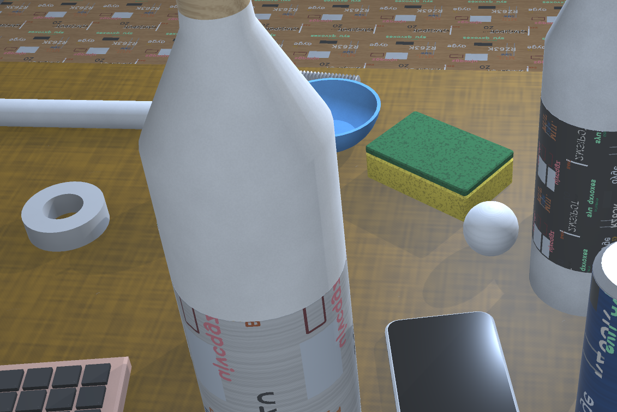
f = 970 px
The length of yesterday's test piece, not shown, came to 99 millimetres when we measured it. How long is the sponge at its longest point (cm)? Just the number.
10.8
